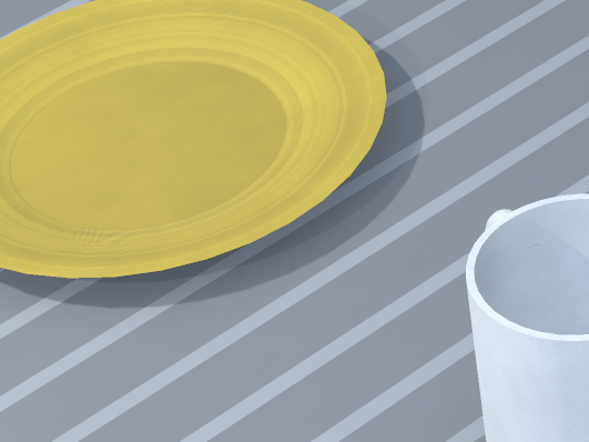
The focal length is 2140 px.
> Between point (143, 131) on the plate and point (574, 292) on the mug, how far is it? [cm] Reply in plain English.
A straight line from point (574, 292) on the mug to point (143, 131) on the plate would be 29.8 cm long.
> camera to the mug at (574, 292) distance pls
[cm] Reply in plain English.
In camera coordinates, the mug at (574, 292) has a depth of 80.6 cm.
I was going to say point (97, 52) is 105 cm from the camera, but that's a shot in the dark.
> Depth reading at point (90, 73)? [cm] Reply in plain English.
The distance from the camera to point (90, 73) is 107.9 cm.
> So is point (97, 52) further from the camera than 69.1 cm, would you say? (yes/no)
yes
